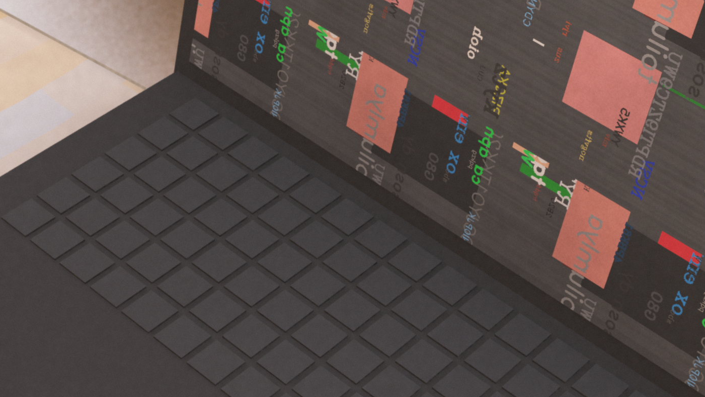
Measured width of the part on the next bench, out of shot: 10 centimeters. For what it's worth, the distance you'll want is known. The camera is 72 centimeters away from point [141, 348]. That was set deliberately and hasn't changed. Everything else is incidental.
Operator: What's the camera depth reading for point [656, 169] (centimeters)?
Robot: Measured from the camera, point [656, 169] is 67.7 centimeters away.
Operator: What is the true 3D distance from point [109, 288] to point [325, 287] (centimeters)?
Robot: From point [109, 288] to point [325, 287] it is 10.2 centimeters.
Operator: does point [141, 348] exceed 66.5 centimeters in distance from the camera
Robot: Yes.
